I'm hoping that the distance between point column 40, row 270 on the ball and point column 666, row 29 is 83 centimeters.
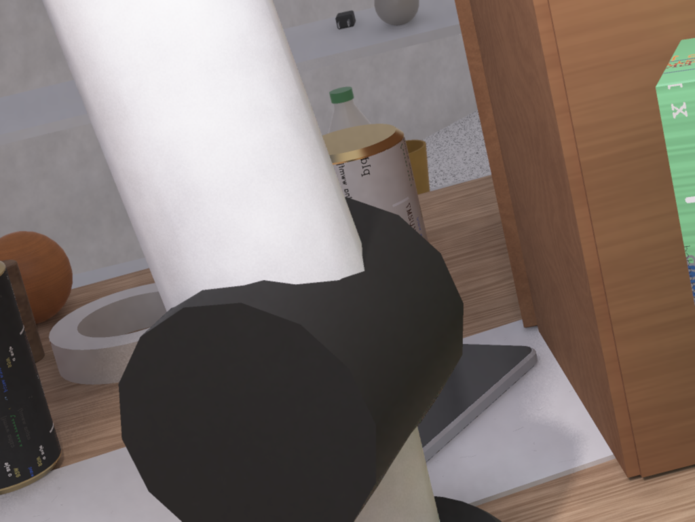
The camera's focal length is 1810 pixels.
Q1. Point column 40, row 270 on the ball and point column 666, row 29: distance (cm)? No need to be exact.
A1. 60 centimeters

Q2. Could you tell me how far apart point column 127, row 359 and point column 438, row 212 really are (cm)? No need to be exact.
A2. 30 centimeters

